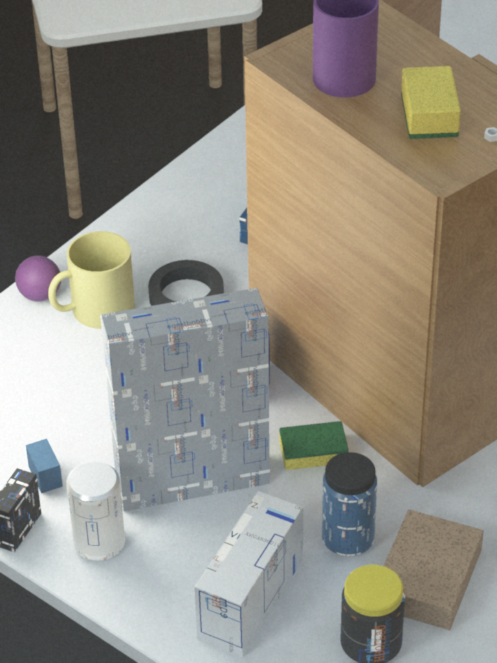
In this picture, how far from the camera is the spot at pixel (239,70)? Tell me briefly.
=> About 438cm.
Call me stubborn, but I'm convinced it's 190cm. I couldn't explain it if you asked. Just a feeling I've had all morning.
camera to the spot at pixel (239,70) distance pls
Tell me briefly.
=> Close to 438cm.
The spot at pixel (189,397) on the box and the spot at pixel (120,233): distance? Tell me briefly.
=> Around 58cm.
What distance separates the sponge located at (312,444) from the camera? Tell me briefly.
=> Looks like 253cm.
